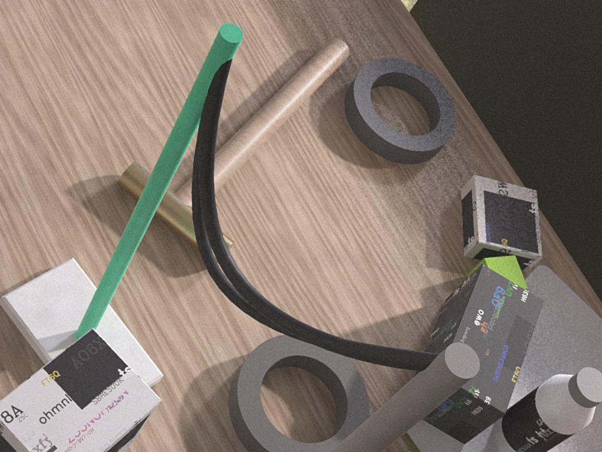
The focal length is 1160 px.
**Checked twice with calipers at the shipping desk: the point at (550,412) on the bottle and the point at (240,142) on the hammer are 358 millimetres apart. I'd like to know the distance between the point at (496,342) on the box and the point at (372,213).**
187 millimetres.

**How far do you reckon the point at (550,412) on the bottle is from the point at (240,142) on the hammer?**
358 millimetres.

